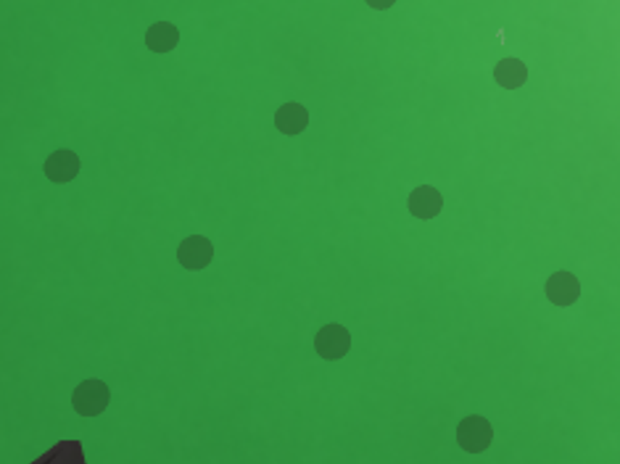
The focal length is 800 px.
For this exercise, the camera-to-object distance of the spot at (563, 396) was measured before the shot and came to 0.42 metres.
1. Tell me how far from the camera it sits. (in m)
0.42
